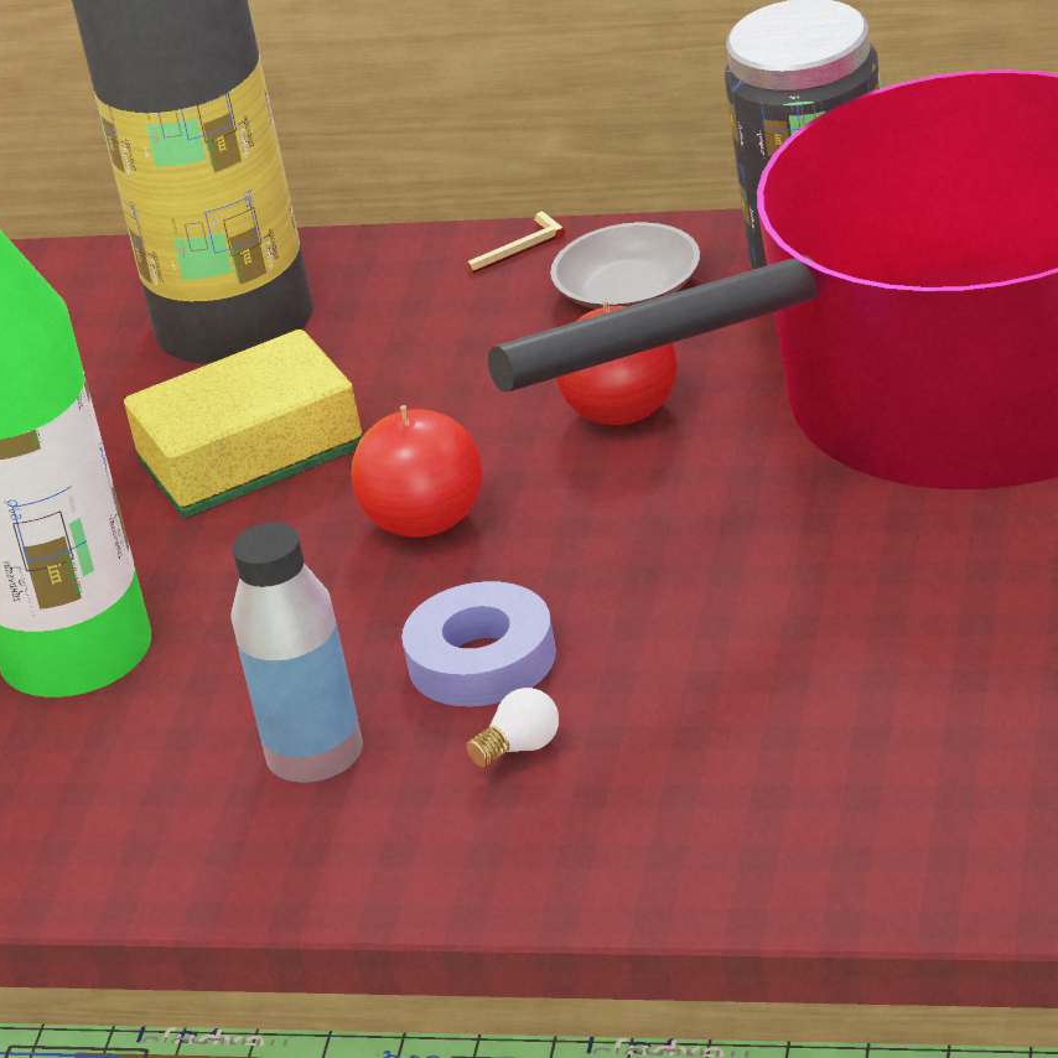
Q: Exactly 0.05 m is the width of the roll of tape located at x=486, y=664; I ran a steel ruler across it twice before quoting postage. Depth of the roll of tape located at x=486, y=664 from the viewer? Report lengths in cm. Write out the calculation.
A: Physical size ≈ 5.0 cm (as stated)
Edge pixels: (407, 658), (551, 629)
Apparent size = √((551 - 407)² + (658 - 629)²) = 147 px
Focal length ≈ 3720 px
Distance from the camera = focal length × physical size / apparent size = 3720 × 5.0 / 147 = 126.5 cm
